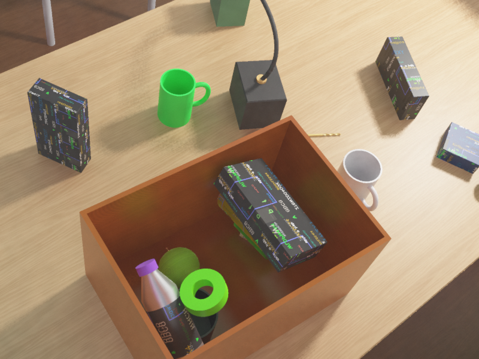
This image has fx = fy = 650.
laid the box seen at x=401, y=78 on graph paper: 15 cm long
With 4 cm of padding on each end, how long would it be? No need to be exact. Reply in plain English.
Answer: That would be 23 cm.
